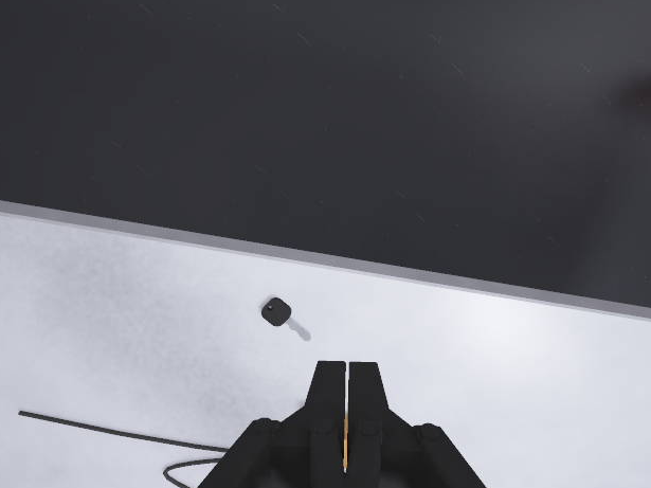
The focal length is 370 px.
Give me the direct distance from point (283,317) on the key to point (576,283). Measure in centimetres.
97.4 cm

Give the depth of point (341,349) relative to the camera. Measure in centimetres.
28.4 cm

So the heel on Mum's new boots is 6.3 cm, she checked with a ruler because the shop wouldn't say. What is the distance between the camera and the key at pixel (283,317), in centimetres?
27.4 cm

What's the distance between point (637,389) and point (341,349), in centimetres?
24.2 cm

